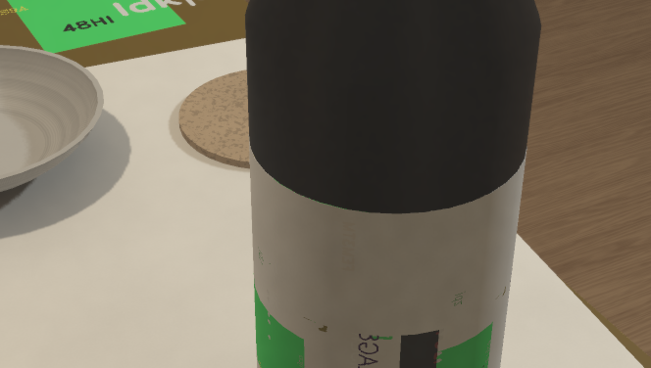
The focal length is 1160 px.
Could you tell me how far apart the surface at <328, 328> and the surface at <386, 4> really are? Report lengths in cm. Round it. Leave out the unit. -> 9
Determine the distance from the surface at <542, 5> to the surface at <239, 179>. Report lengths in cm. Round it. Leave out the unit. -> 186
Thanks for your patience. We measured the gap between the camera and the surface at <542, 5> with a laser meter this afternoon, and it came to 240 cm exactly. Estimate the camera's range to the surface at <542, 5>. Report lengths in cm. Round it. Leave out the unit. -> 240
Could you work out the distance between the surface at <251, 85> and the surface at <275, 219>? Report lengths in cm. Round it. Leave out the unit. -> 4
